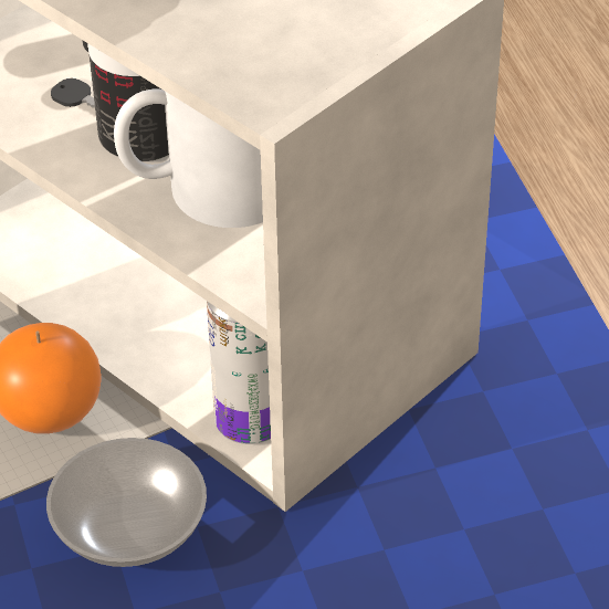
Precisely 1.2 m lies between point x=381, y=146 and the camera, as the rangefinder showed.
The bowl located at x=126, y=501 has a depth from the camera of 1.35 m.
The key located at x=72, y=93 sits 1.39 m from the camera.
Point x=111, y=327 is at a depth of 1.45 m.
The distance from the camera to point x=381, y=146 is 1.2 m.
